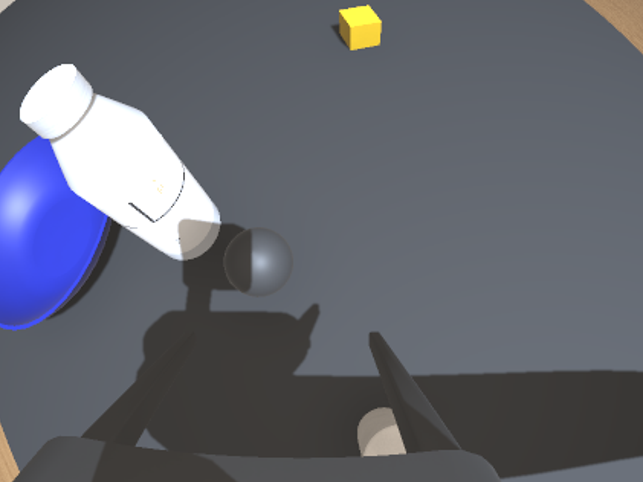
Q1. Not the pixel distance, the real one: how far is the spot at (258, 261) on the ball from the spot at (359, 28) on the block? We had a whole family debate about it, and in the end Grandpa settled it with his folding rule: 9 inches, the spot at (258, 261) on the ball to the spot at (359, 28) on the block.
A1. 9 inches

